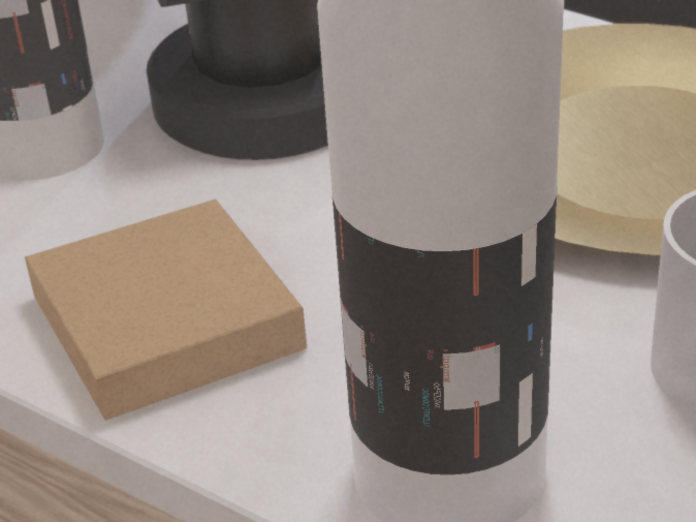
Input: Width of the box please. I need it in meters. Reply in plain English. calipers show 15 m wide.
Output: About 0.11 m, going by the photo. Is 15 m a typo?
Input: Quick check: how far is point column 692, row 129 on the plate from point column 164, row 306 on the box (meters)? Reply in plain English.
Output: Looks like 0.353 m.
